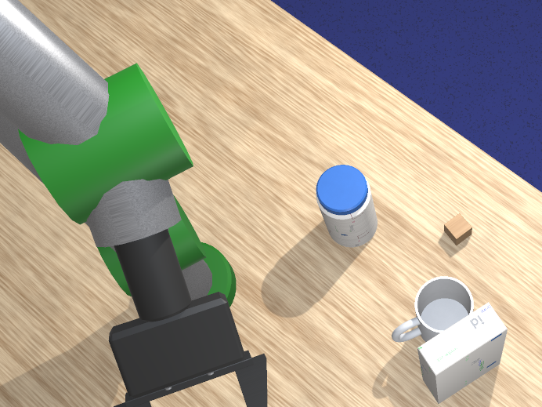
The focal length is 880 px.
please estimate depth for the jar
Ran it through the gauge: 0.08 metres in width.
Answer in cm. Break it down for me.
Actual size = 8.0 cm (as stated)
Edges: (322, 214), (372, 197)
Size in pixels = sqrt((372 - 322)^2 + (214 - 197)^2) = 53 px
Depth = focal length * actual size / size in pixels = 880 * 8.0 / 53 = 132.8 cm
